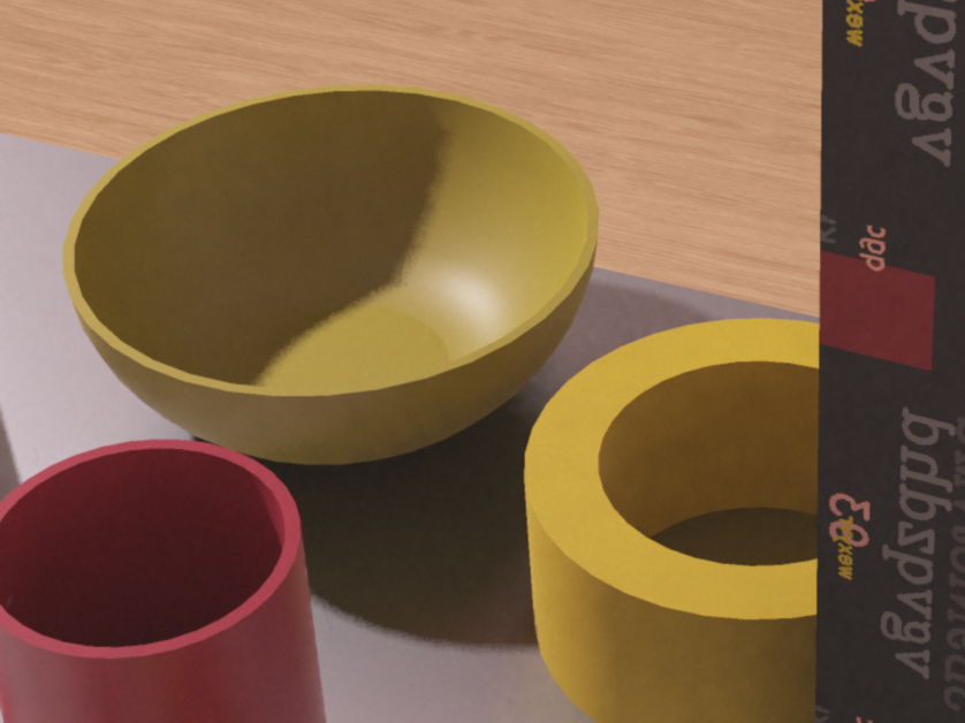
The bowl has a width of 13.8cm.
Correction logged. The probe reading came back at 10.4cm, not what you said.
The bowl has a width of 10.4cm.
